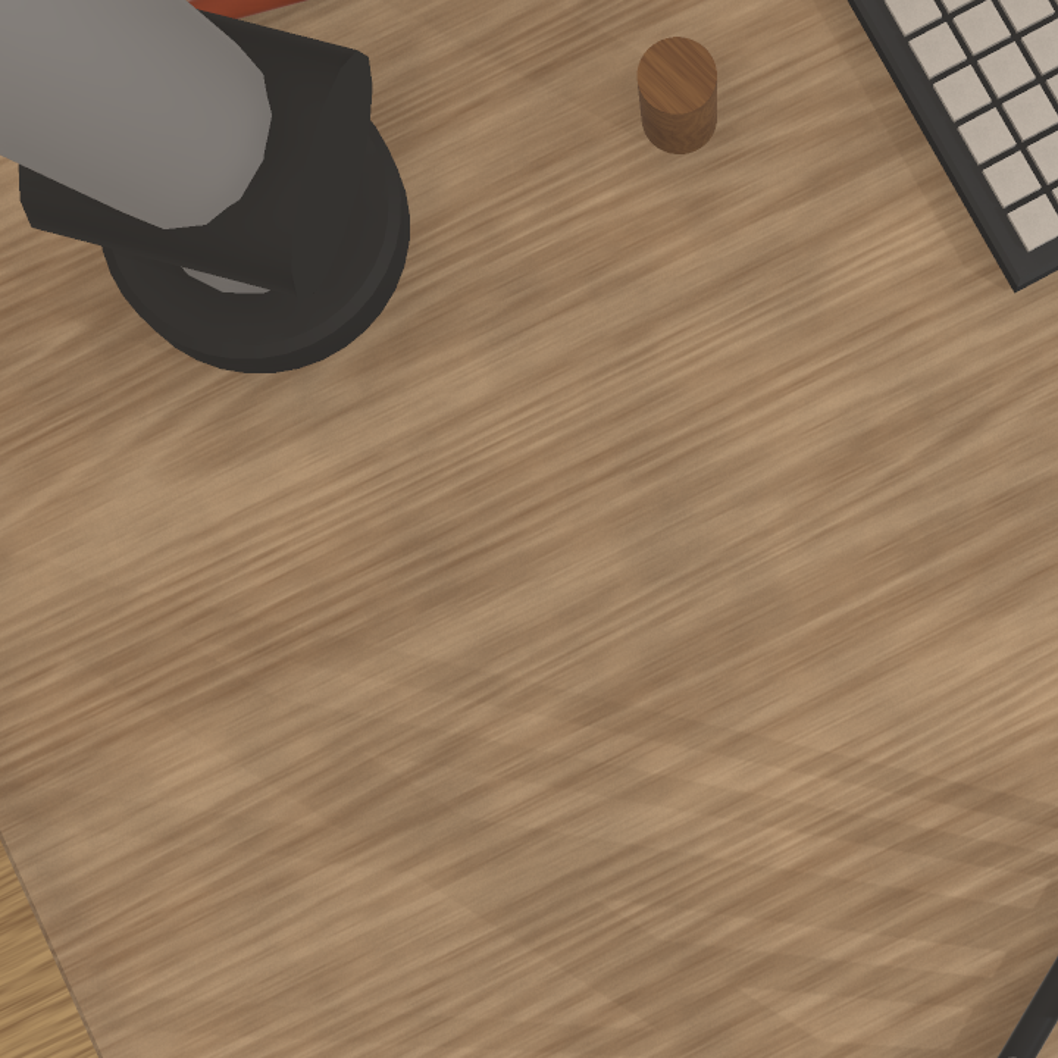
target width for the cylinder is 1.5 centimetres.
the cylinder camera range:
90.1 centimetres
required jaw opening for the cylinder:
2.8 centimetres
